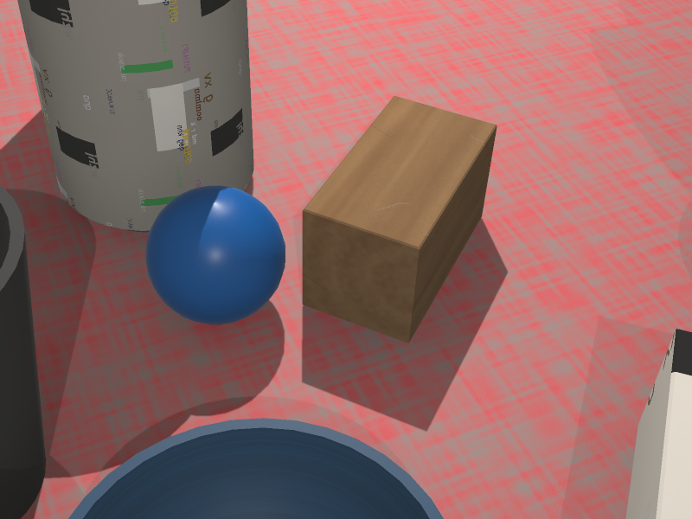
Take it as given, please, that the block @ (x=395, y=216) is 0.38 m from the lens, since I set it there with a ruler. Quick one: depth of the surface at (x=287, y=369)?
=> ~0.392 m.
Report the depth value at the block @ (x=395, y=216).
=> 0.38 m.
